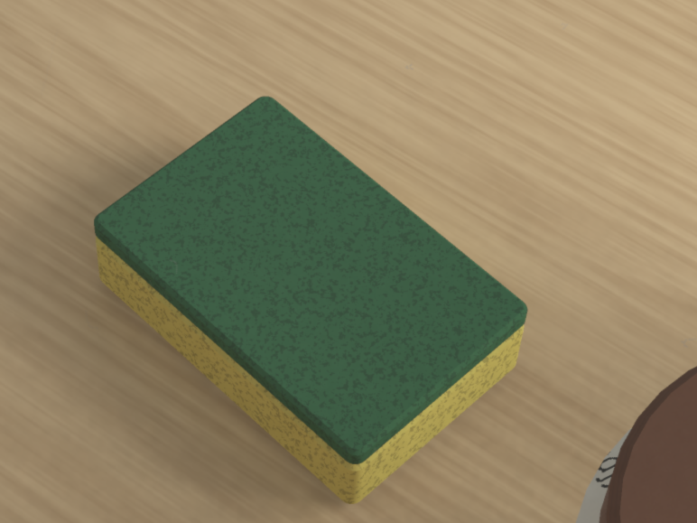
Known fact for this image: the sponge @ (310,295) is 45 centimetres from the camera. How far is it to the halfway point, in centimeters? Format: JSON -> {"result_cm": 22.5}
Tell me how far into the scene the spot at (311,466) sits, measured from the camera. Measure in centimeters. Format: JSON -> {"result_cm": 44.8}
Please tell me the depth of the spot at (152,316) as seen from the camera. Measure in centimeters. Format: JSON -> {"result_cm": 46.7}
